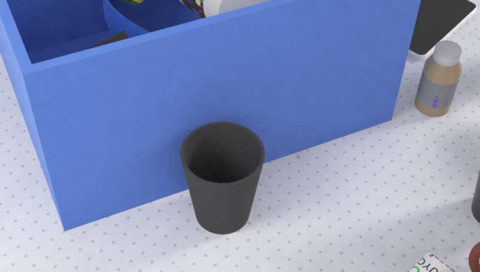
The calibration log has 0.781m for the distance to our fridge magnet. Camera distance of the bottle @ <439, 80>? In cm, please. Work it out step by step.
Real span ~ 9.5 cm
Edges: (428, 115), (450, 41)
Span in pixels = sqrt((450 - 428)**2 + (115 - 41)**2) = 77 px
Focal length ~ 740 px
Depth = focal length * real span / span in pixels = 740 * 9.5 / 77 = 91.3 cm
